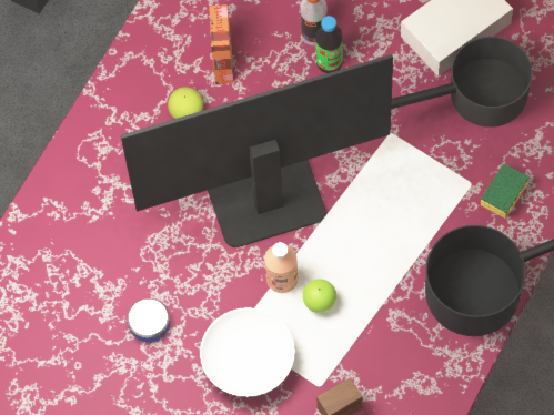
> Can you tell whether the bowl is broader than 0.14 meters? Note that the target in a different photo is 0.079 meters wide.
yes
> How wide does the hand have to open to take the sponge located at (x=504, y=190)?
0.07 meters
